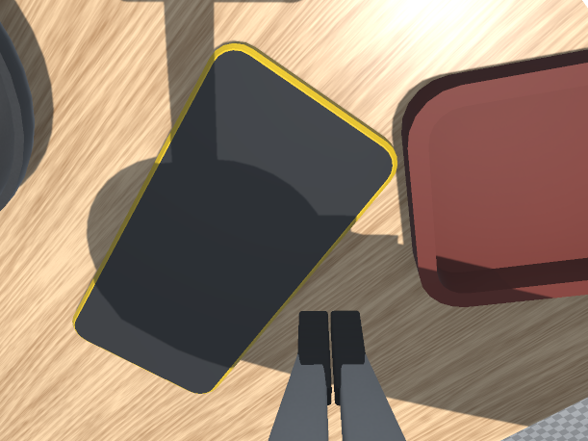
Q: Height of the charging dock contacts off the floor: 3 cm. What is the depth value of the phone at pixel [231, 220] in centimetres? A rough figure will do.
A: Roughly 18 cm.
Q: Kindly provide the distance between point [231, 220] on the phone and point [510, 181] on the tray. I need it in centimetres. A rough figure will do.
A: I'd say 11 cm.
